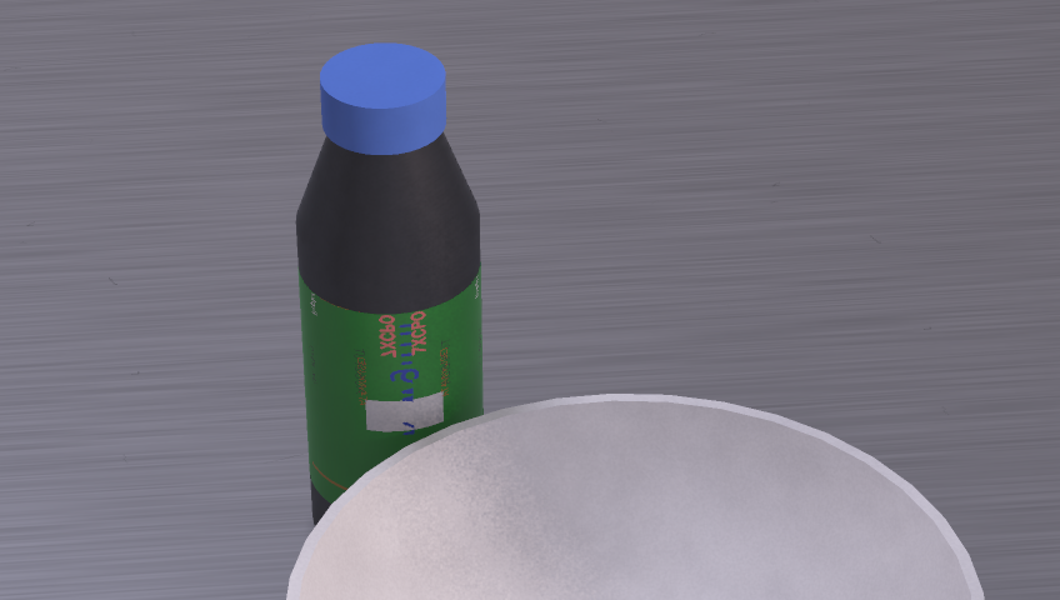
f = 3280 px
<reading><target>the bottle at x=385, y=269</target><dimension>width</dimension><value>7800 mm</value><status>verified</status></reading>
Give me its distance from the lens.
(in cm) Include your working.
7800 mm can't be right, so I'll go by the picture.
Actual size: about 4.5 cm
Edges: (298, 286), (481, 278)
Apparent size = sqrt((481 - 298)^2 + (286 - 278)^2) = 183 px
Distance from the camera = focal length * actual size / apparent size = 3280 * 4.5 / 183 = 80.7 cm
